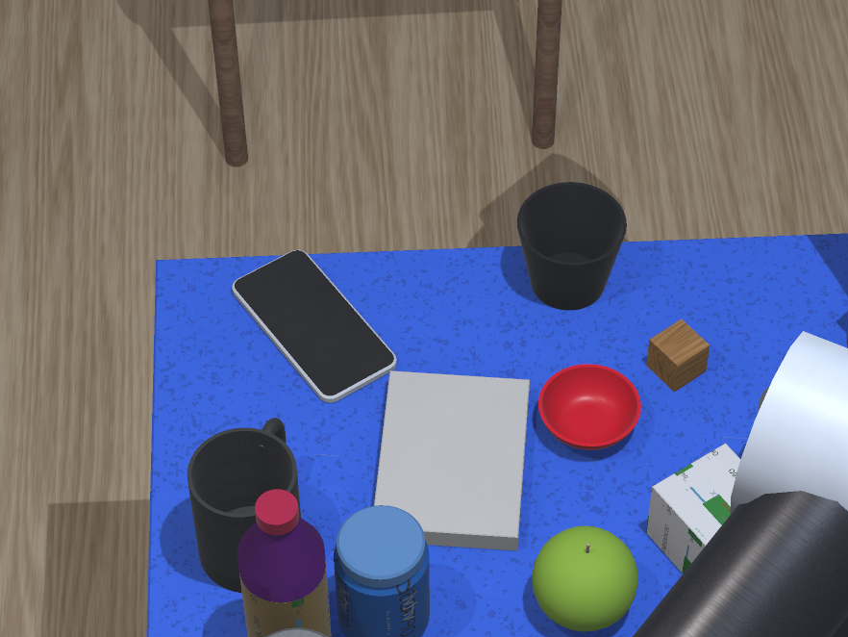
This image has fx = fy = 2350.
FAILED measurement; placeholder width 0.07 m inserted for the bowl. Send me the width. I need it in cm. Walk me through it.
Depth ≈ 190.0 cm
Opposite edges: (538, 407), (640, 407)
Apparent size = 640 - 538 = 102 px
Real size = depth × apparent size / focal length = 190.0 × 102 / 2350 = 8.2 cm
